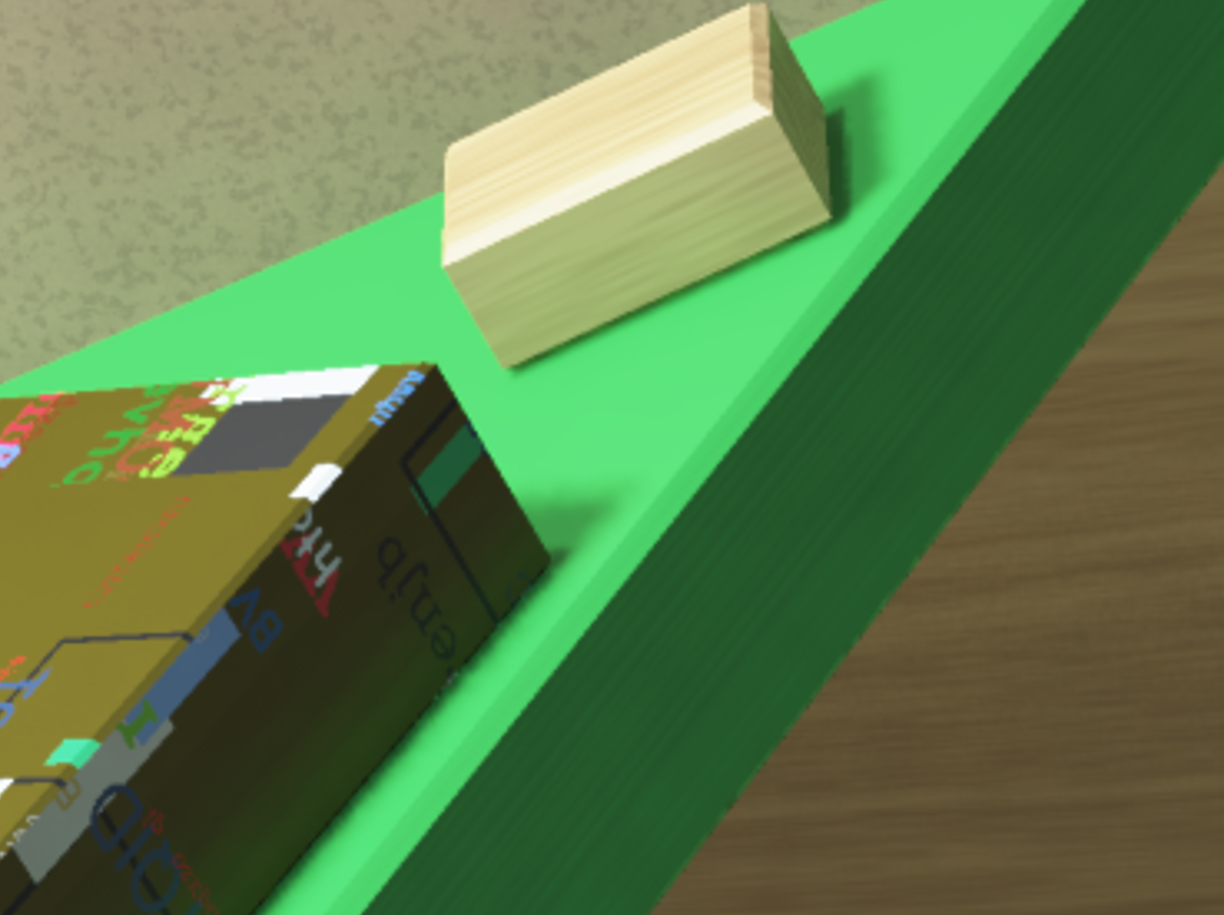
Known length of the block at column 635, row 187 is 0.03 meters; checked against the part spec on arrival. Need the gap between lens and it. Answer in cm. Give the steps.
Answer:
Actual size: about 3.0 cm (given)
Endpoints: (450, 275), (816, 102)
Apparent size = sqrt((816 - 450)^2 + (275 - 102)^2) = 405 px
Focal length: about 8600 px
Depth = focal length * actual size / apparent size = 8600 * 3.0 / 405 = 63.7 cm
